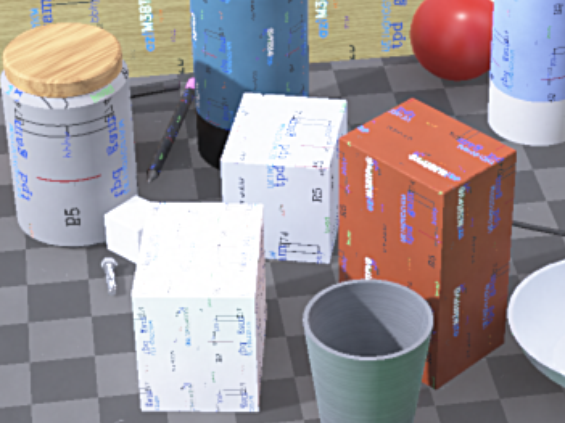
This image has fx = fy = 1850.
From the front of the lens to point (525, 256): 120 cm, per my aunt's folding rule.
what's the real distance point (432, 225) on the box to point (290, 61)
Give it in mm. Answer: 251 mm
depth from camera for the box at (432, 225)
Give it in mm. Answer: 1030 mm
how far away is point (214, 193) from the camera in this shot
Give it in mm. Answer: 1265 mm
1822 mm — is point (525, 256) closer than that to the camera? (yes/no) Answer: Yes
